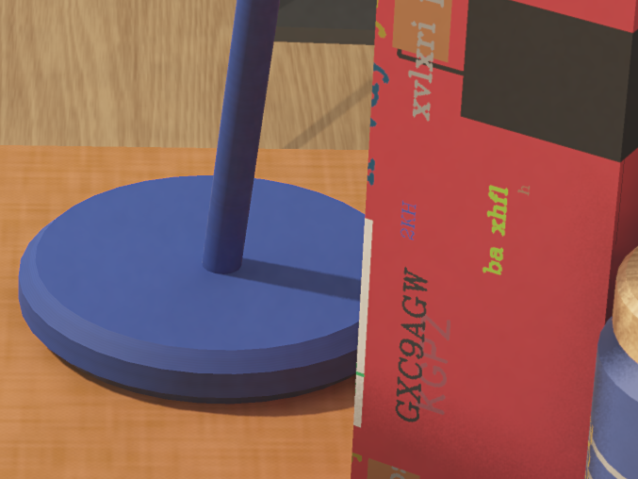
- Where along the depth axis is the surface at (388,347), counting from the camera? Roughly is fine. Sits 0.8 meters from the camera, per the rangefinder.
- 0.8 meters
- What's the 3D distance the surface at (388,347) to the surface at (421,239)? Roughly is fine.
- 0.03 meters
